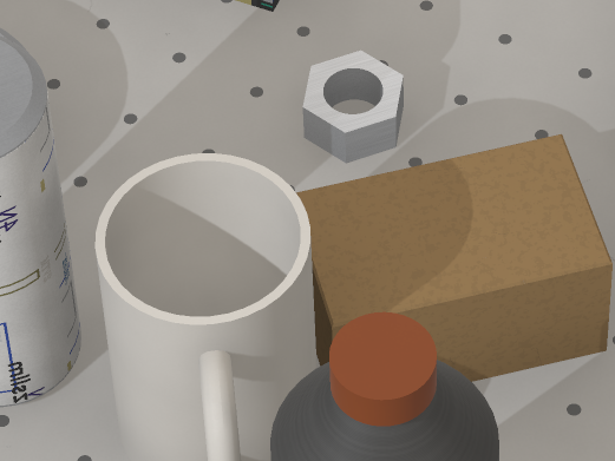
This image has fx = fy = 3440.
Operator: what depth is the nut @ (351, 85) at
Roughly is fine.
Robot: About 119 cm.
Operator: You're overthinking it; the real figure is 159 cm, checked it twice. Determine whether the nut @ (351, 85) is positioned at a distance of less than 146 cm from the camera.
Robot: No
